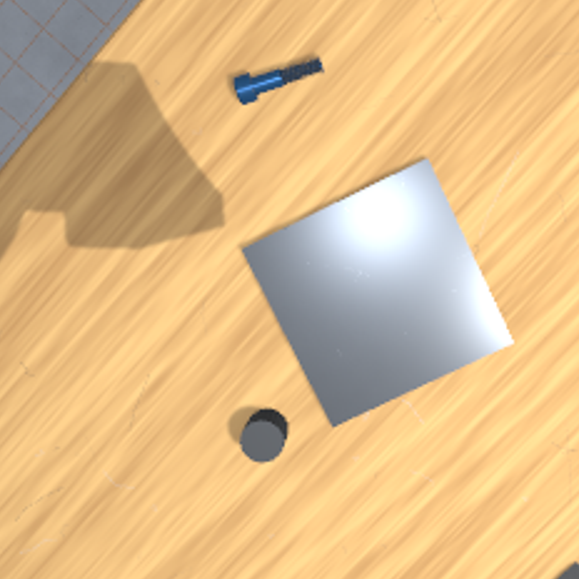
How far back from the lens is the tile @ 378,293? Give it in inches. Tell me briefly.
14.4 inches.
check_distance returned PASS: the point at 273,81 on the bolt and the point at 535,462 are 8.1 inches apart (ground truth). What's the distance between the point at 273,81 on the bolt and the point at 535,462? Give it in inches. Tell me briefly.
Straight line: 8.1 inches.
